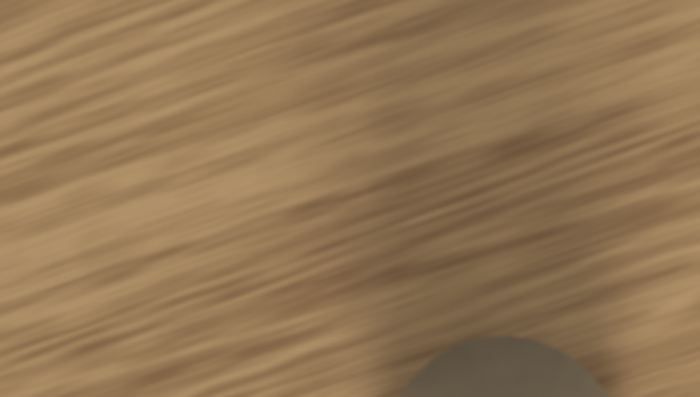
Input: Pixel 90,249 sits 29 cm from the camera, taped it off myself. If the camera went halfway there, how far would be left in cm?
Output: 14.5 cm.
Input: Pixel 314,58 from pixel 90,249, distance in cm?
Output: 5.7 cm.
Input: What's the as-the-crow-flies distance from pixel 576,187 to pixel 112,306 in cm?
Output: 9.2 cm.
